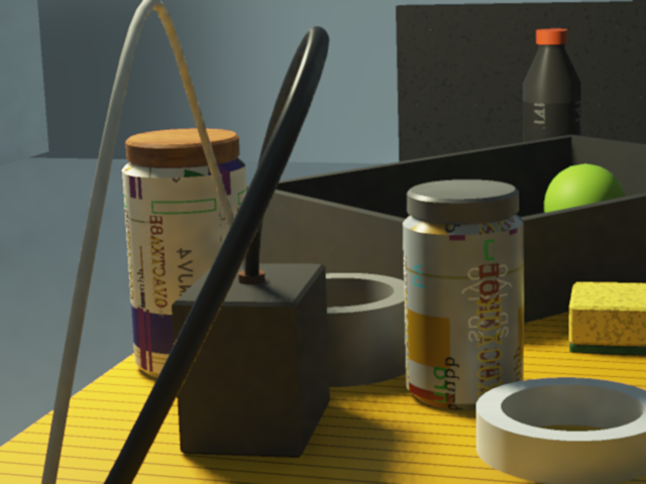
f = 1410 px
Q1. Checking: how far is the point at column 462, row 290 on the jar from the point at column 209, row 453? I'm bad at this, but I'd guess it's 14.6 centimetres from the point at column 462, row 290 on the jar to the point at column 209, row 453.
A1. around 17.1 centimetres

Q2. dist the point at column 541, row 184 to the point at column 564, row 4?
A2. around 35.7 centimetres

